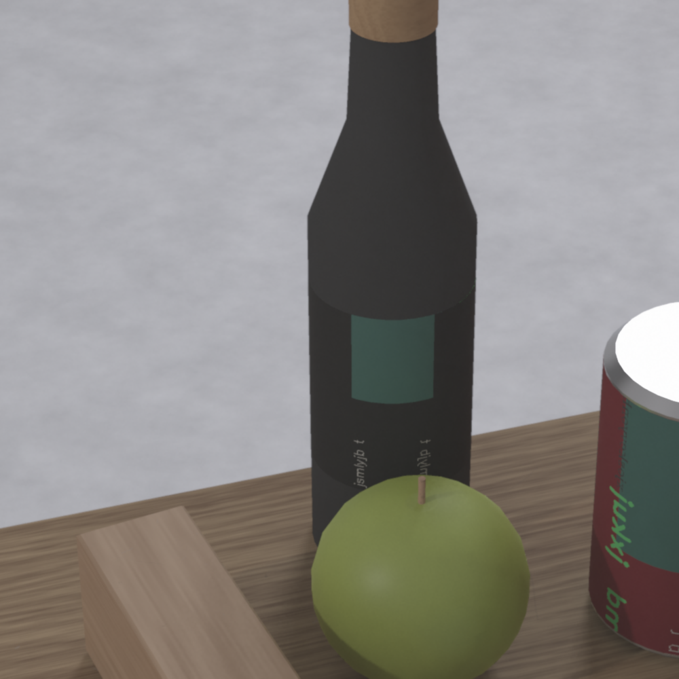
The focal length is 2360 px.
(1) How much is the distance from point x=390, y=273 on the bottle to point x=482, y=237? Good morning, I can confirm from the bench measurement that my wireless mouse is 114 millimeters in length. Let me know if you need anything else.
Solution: 1676 millimeters
